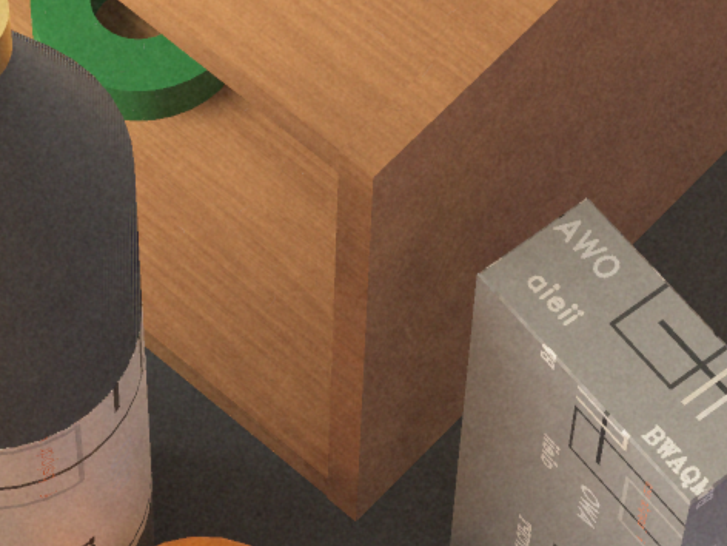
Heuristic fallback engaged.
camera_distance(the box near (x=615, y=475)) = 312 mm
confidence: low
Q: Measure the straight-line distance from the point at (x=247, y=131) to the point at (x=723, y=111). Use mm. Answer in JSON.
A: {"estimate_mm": 155}
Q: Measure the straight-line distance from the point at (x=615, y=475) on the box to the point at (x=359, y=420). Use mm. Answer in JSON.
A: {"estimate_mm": 123}
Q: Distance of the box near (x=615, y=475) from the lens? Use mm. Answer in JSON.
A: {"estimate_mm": 1112}
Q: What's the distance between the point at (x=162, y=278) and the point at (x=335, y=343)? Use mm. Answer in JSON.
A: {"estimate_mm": 130}
